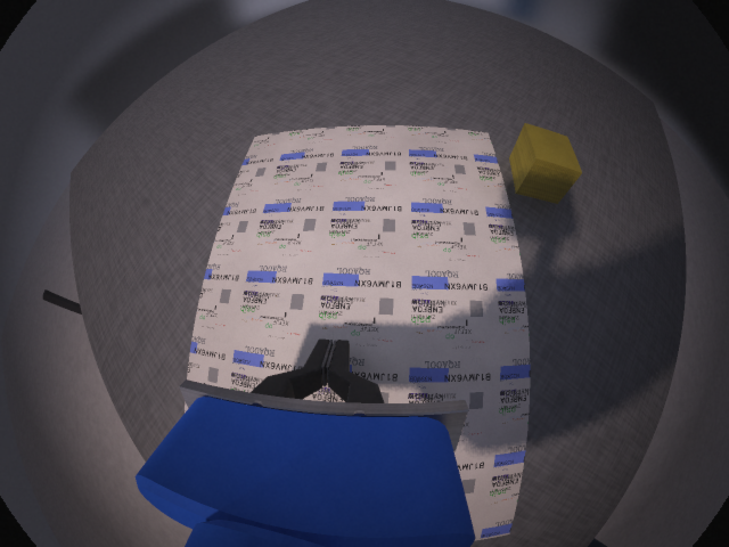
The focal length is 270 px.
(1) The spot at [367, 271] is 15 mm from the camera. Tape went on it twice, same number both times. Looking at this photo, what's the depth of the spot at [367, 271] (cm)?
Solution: 15 mm can't be right. It looks like about 15 centimetres.
